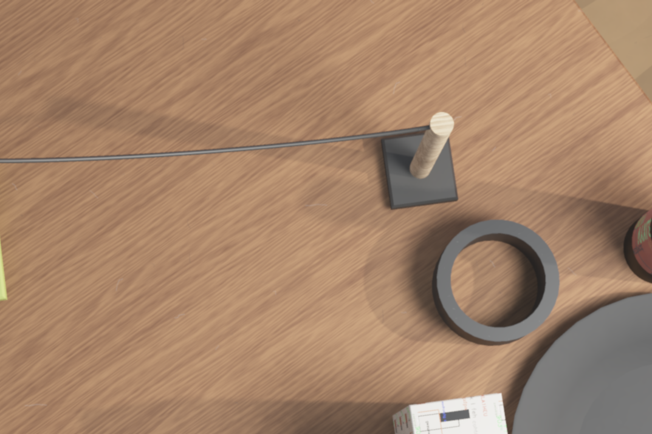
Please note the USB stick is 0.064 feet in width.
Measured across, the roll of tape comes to 0.3 feet.
